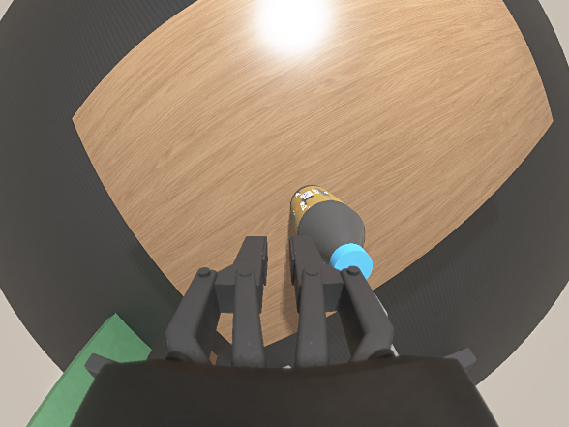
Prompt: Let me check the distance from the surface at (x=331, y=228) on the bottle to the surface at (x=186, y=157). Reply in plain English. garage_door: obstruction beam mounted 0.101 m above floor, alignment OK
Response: It's about 0.26 m.

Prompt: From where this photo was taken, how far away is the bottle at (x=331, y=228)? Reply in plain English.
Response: Its depth is about 0.186 m.

